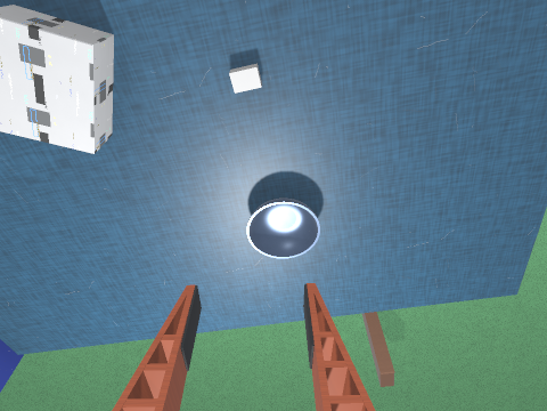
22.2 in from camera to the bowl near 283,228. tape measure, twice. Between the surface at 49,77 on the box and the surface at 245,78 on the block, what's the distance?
8.4 in
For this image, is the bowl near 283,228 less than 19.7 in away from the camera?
nope
